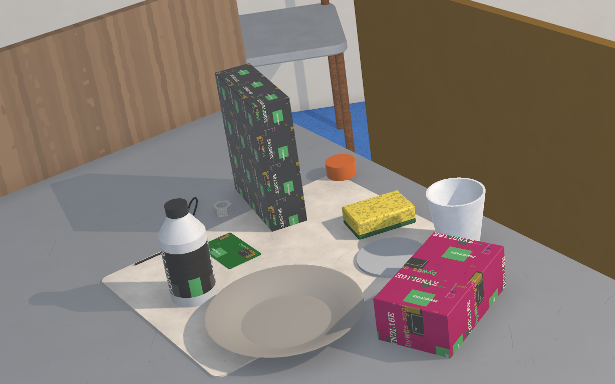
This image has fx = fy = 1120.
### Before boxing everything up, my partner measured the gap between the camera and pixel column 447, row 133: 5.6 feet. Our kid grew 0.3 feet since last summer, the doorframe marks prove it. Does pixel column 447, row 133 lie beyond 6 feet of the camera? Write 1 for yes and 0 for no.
0

